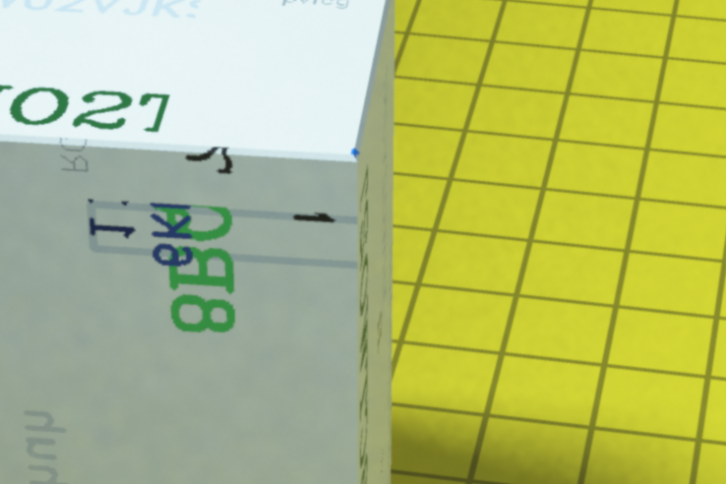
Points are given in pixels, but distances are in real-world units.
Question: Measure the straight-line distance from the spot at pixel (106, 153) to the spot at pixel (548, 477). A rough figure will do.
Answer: ~28 cm

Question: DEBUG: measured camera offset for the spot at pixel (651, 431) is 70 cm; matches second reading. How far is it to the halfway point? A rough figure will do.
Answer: 35 cm

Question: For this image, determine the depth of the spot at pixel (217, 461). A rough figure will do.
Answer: ~46 cm

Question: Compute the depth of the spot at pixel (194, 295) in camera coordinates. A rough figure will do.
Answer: ~44 cm

